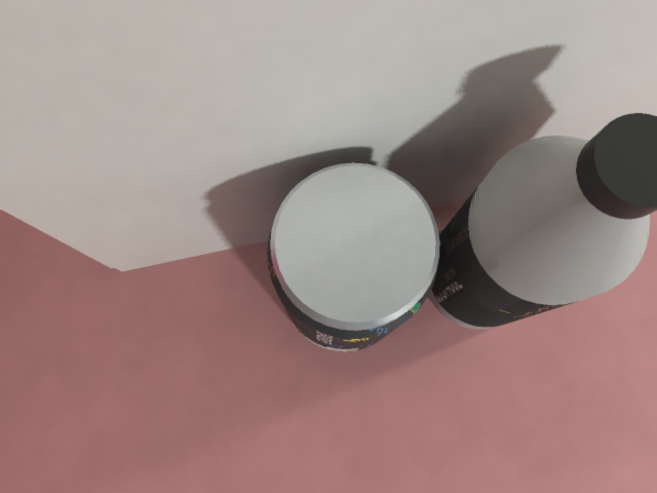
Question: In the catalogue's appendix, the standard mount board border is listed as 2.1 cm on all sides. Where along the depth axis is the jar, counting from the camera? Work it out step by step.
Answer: Physical size ~ 7.2 cm
Opposite edges: (276, 292), (432, 214)
Apparent size = sqrt((432 - 276)**2 + (292 - 214)**2) = 174 px
Focal length ~ 590 px
Distance = focal length * physical size / apparent size = 590 * 7.2 / 174 = 24.4 cm
